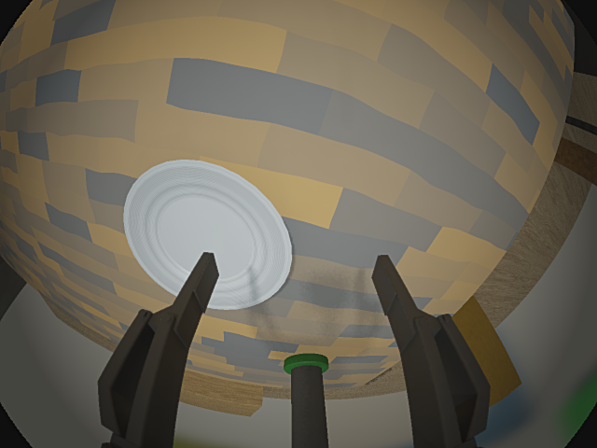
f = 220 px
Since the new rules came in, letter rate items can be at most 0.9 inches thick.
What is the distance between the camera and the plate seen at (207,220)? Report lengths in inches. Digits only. 7.7
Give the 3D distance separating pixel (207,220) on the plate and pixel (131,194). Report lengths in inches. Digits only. 3.2
